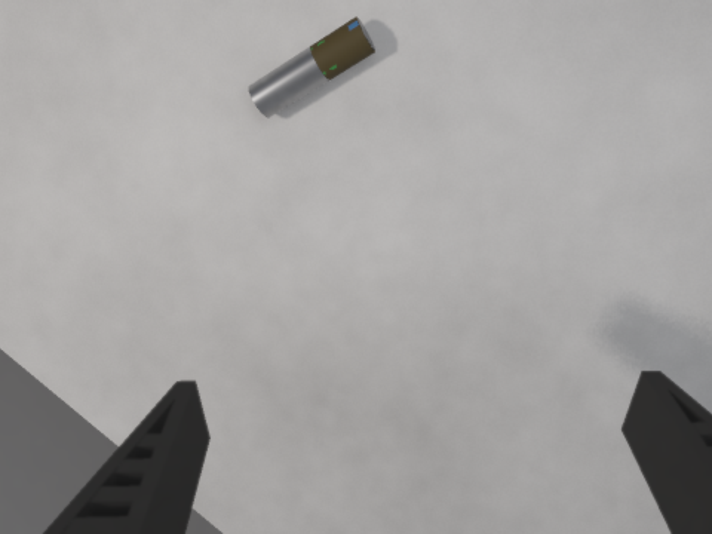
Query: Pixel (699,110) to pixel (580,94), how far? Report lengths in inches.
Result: 1.6
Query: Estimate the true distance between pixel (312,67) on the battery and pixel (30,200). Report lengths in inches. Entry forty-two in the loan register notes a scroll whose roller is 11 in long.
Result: 6.1
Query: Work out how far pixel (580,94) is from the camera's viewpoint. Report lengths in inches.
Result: 7.9
